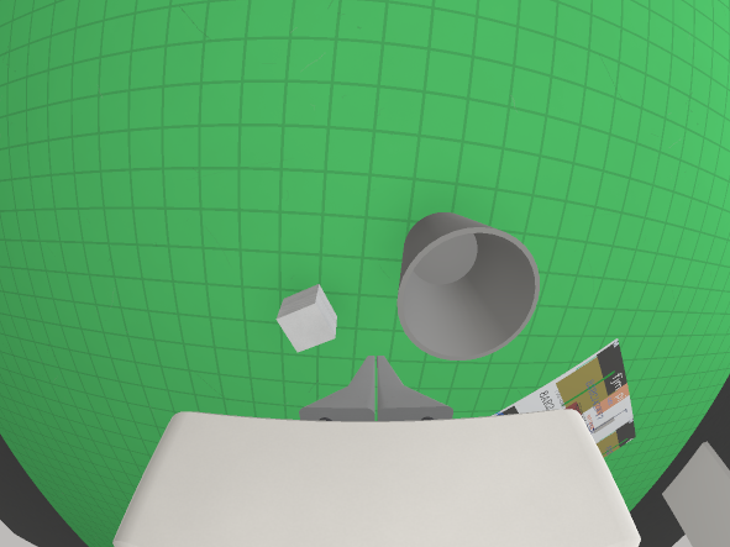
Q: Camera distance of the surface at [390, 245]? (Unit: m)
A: 0.26
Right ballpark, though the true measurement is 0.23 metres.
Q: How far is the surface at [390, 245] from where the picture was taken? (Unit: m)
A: 0.23
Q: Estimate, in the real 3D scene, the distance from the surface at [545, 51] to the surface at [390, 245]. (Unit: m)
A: 0.16
